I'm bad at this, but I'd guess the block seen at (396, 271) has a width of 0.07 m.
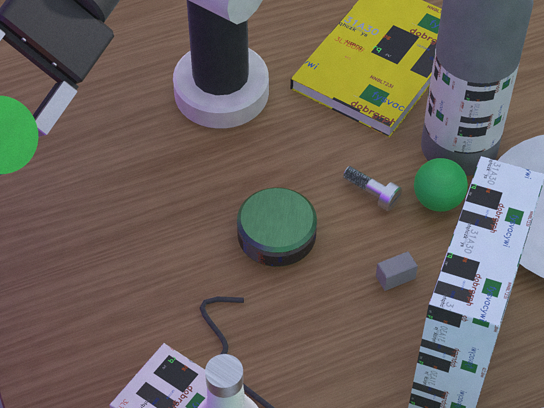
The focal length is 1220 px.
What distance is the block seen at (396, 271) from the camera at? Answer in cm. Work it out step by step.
Real size ~ 3.0 cm
Opposite edges: (391, 257), (401, 284)
Size in the image = sqrt((401 - 391)**2 + (284 - 257)**2) = 29 px
Depth = focal length * real size / size in the image = 1220 * 3.0 / 29 = 126.2 cm
